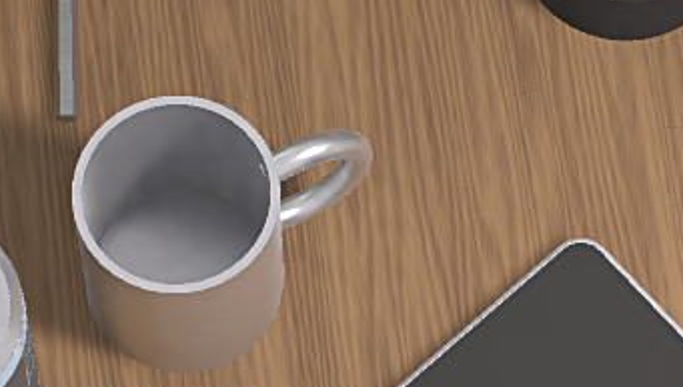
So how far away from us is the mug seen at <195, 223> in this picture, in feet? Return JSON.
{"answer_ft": 5.7}
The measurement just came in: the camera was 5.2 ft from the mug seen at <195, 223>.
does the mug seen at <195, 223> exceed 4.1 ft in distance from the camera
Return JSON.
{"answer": true}
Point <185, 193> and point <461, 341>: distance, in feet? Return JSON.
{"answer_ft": 0.3}
